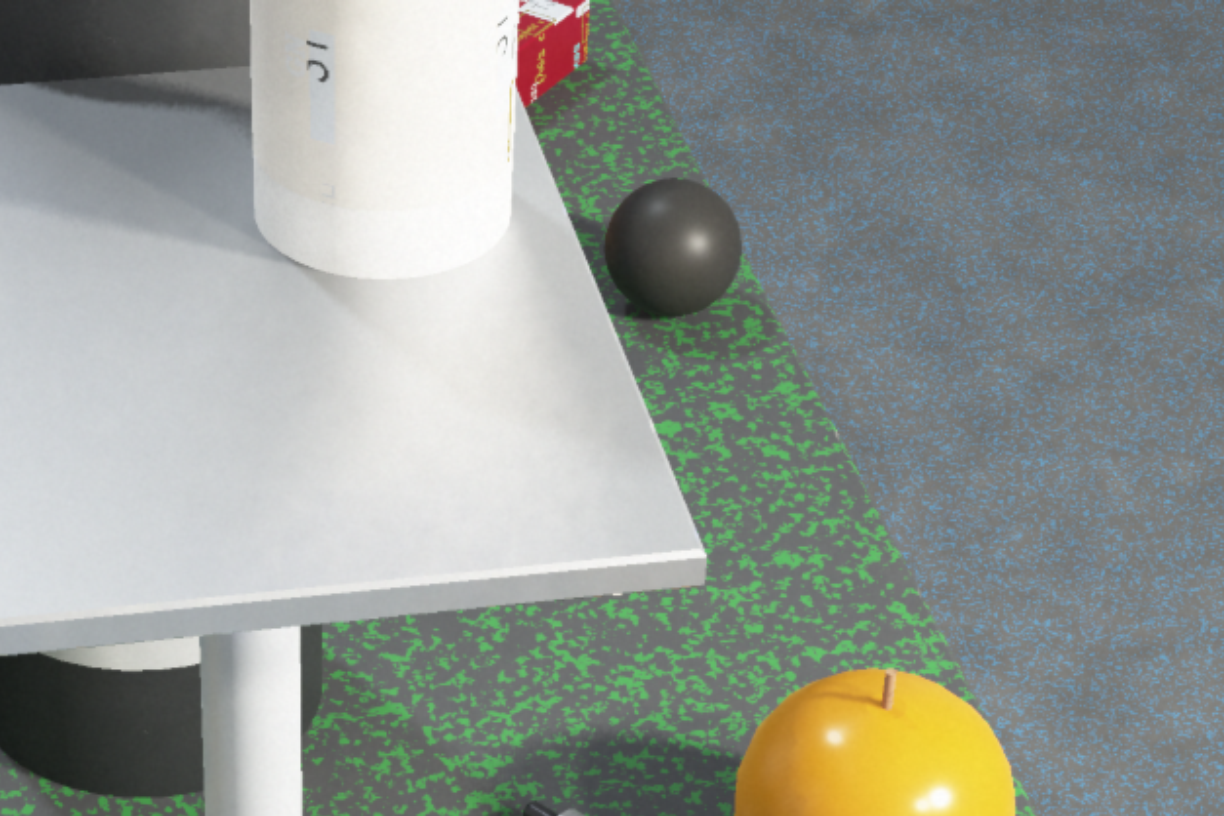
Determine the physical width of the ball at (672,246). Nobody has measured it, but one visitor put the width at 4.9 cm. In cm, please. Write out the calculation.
Depth ≈ 99.8 cm
Opposite edges: (606, 246), (740, 246)
Size in the image = 740 - 606 = 134 px
Focal length ≈ 3480 px
Physical size = depth * size in the image / focal length = 99.8 * 134 / 3480 = 3.8 cm
